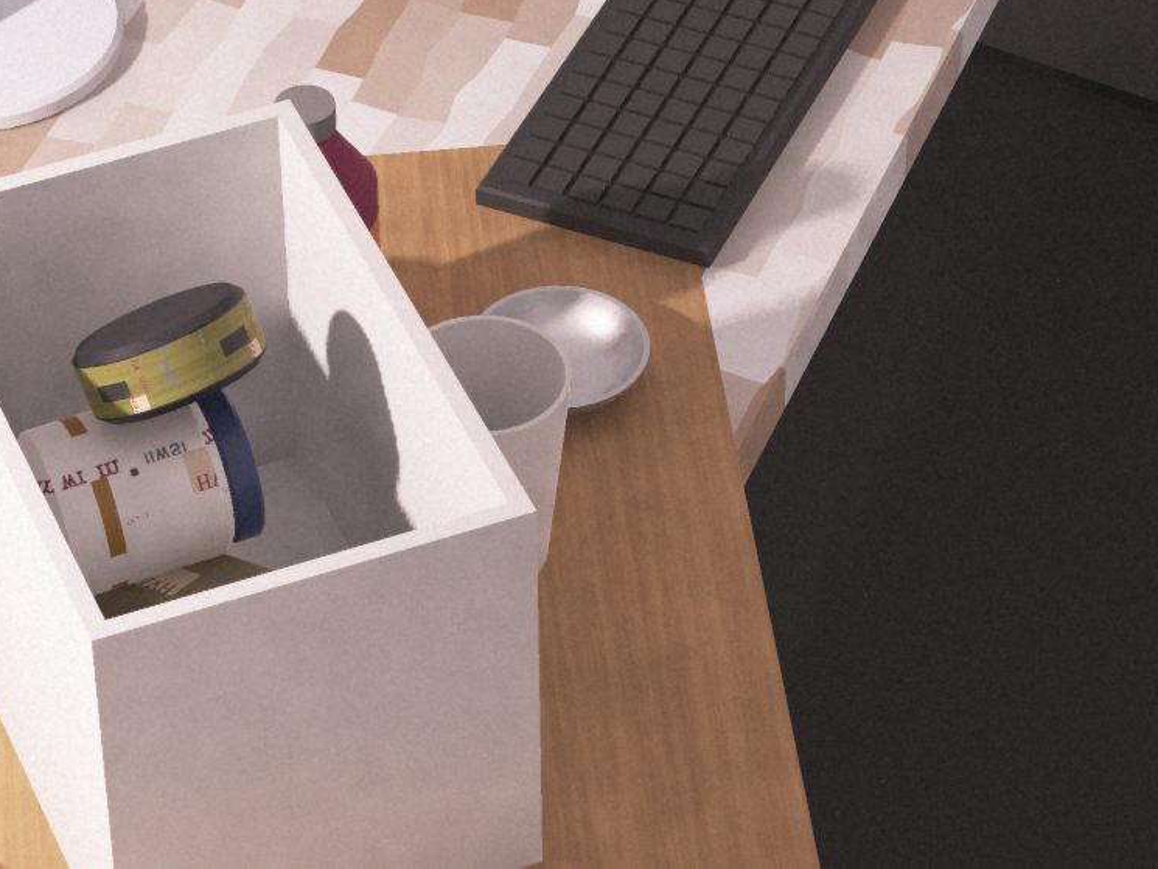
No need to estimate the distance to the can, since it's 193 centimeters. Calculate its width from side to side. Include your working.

Depth = 193.0 cm, as given
Opposite edges: (84, 390), (254, 317)
Size in the image = sqrt((254 - 84)**2 + (390 - 317)**2) = 185 px
Focal length ~ 5120 px
Real size = depth * size in the image / focal length = 193.0 * 185 / 5120 = 7.0 cm
